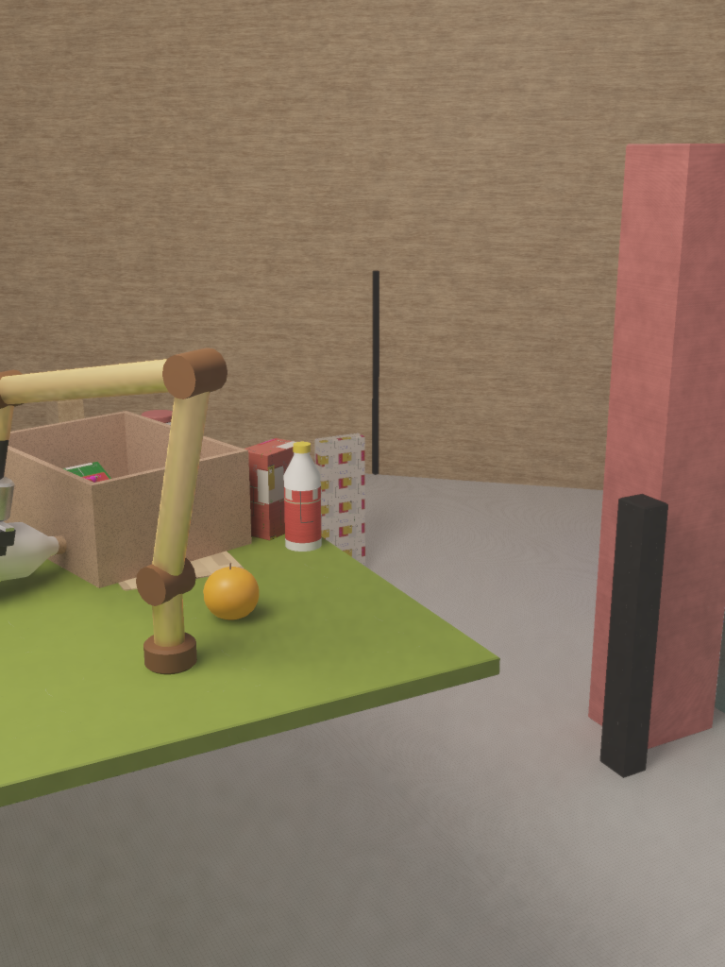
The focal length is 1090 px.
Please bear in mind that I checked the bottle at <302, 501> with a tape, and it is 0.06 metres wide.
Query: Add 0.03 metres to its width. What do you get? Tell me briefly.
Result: It works out to 0.09 metres.
